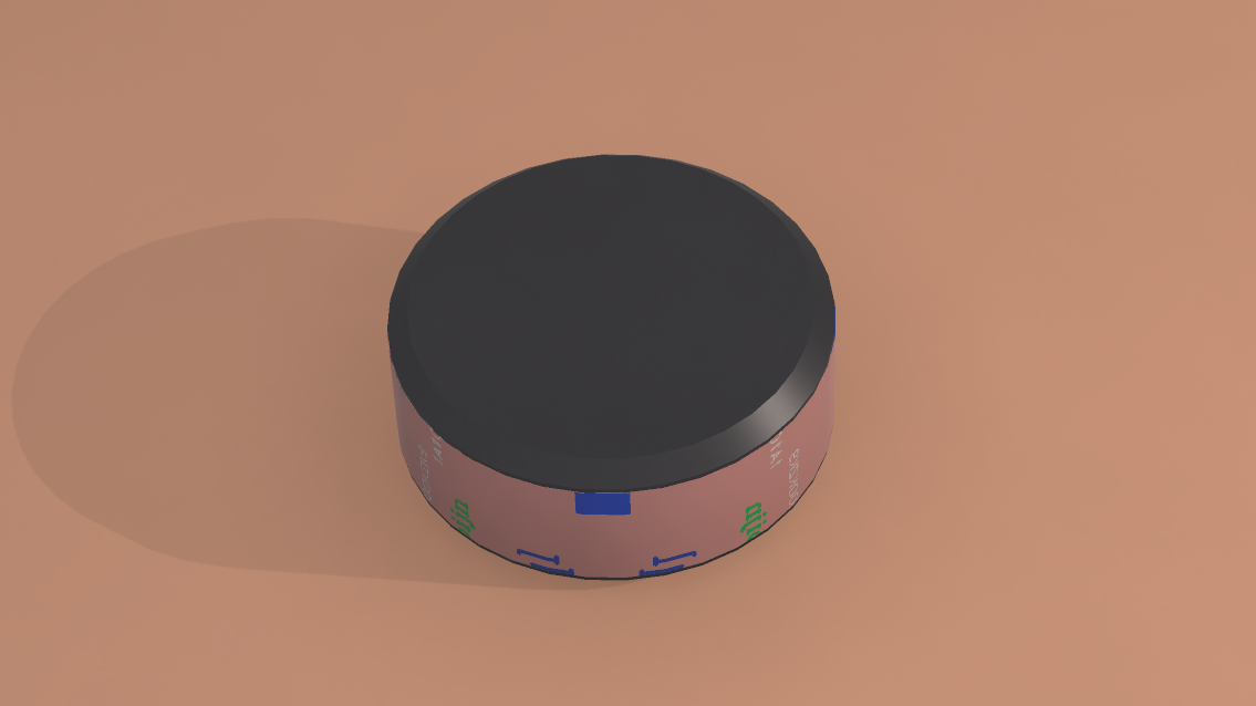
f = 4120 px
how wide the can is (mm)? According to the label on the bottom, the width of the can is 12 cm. 120 mm
